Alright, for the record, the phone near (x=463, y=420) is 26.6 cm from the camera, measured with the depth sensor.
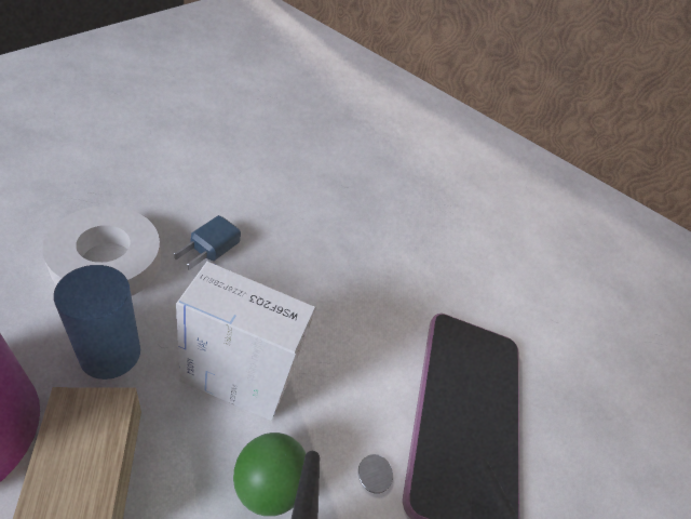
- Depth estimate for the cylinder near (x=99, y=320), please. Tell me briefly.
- 19.6 cm from the camera.
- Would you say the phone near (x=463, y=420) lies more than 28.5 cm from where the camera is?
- no
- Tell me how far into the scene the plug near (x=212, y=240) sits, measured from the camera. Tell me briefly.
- It's 29.3 cm away.
